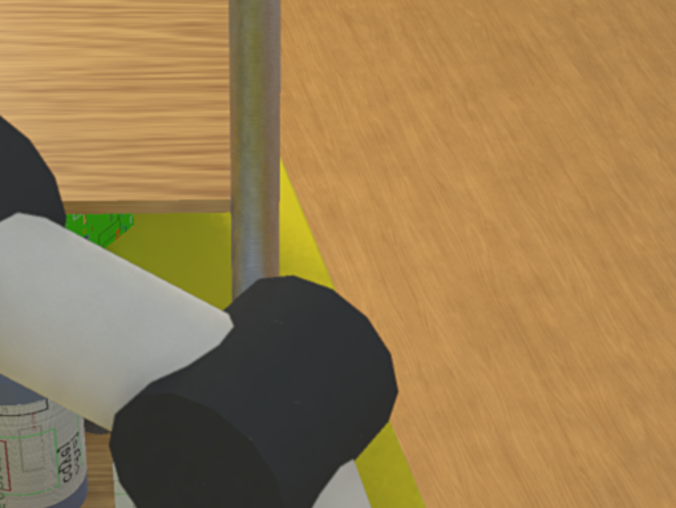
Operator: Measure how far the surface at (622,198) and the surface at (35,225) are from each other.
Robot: 206.7 centimetres
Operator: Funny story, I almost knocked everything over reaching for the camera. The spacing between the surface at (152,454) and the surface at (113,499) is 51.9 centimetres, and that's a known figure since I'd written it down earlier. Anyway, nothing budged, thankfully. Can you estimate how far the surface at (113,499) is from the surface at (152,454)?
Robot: 51.9 centimetres
